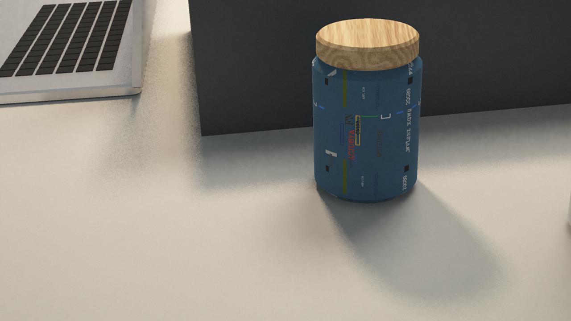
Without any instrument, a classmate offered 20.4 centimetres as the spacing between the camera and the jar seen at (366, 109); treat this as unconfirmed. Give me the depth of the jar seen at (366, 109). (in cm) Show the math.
True size ≈ 7.0 cm
Endpoints: (312, 111), (419, 111)
Apparent size = 419 - 312 = 107 px
Focal length ≈ 760 px
Distance = focal length * true size / apparent size = 760 * 7.0 / 107 = 49.7 cm
